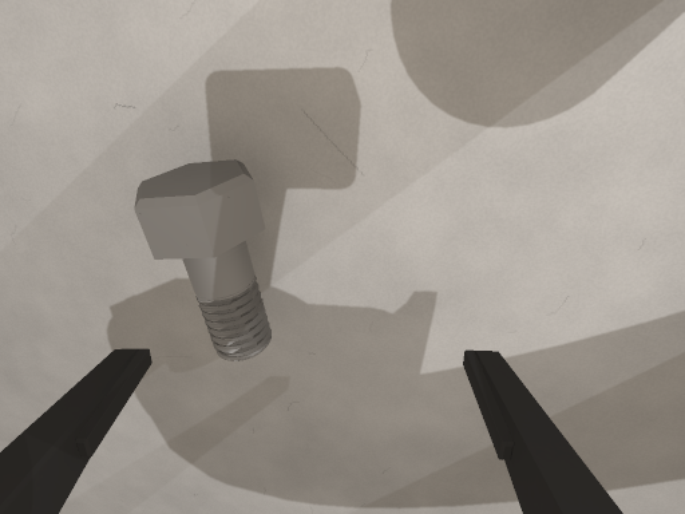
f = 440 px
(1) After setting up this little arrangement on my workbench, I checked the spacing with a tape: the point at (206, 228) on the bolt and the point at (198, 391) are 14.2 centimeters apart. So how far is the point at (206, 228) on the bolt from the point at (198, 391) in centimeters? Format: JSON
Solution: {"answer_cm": 14.2}
